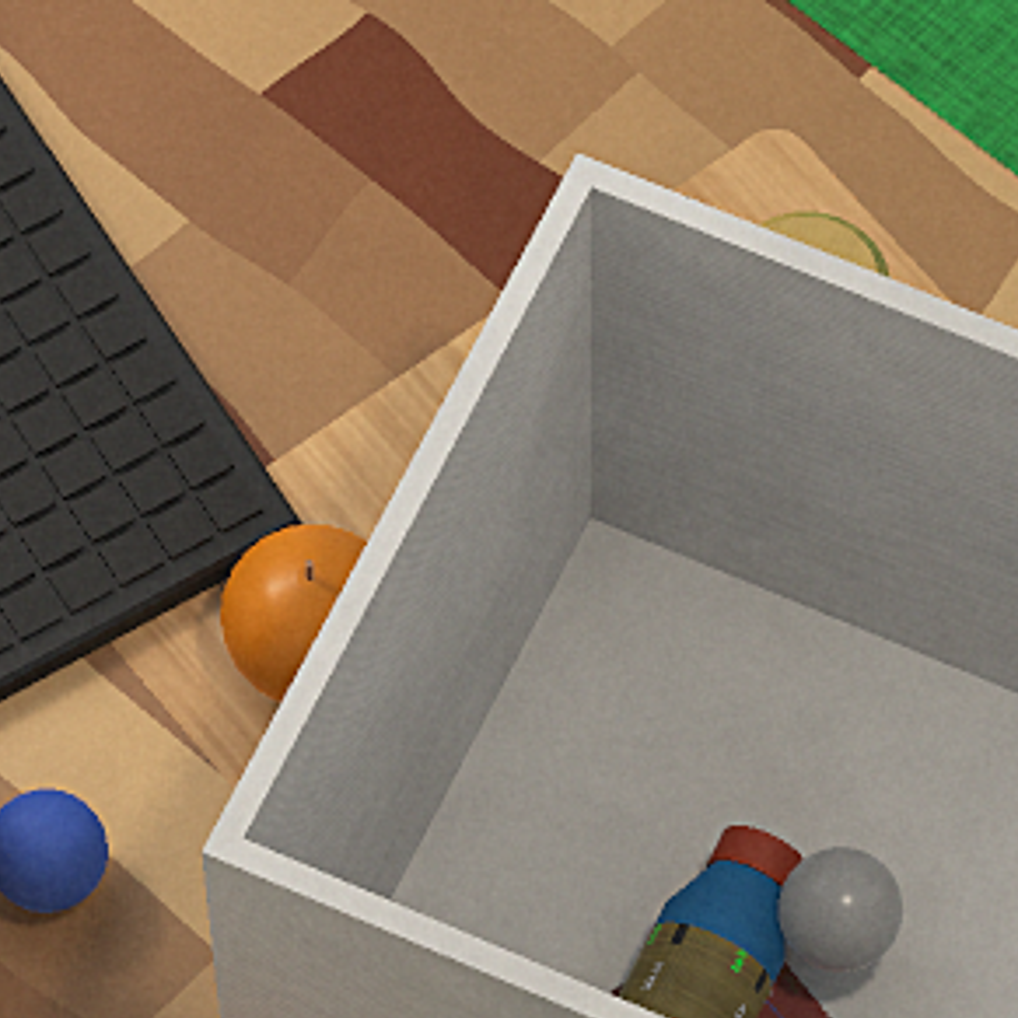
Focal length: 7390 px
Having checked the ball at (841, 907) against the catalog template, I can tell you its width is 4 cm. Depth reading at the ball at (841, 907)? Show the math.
True span ≈ 4.0 cm (as stated)
Edge pixels: (798, 866), (885, 953)
Apparent span = √((885 − 798)² + (953 − 866)²) = 123 px
Depth = focal length × true span ÷ apparent span = 7390 × 4.0 ÷ 123 = 240.3 cm
